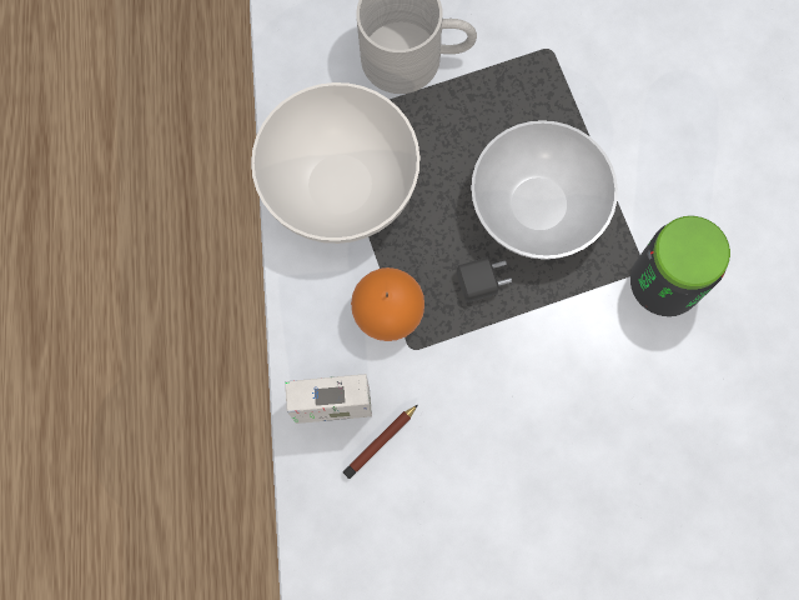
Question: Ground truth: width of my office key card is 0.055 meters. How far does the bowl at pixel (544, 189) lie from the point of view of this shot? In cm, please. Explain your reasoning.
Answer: Real size ≈ 14.5 cm
Endpoints: (493, 139), (595, 241)
Size in pixels = √((595 - 493)² + (241 - 139)²) = 144 px
Focal length ≈ 1060 px
Distance from the camera = focal length · real size / size in pixels = 1060 · 14.5 / 144 = 106.7 cm
